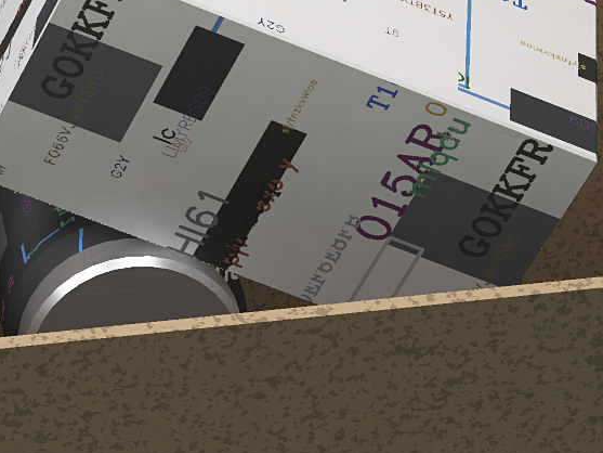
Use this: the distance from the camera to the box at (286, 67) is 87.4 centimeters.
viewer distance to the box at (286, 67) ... 87.4 centimeters
